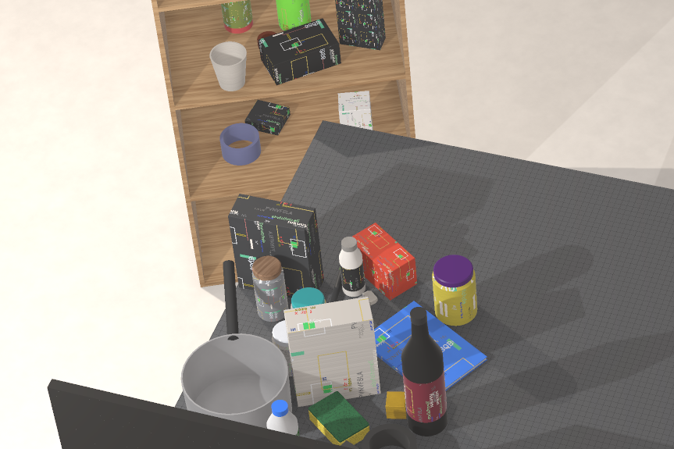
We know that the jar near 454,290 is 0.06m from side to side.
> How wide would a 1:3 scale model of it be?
0.02m
